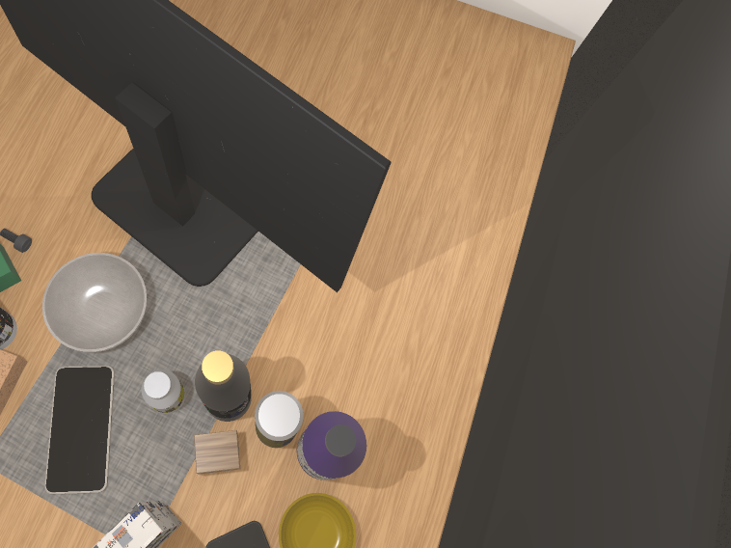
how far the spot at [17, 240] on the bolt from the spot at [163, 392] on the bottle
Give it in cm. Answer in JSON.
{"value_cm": 30.9}
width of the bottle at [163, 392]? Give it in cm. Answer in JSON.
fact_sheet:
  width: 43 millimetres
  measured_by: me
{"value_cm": 4.3}
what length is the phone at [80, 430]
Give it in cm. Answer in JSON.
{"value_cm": 14.9}
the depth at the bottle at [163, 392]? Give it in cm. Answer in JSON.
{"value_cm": 76.4}
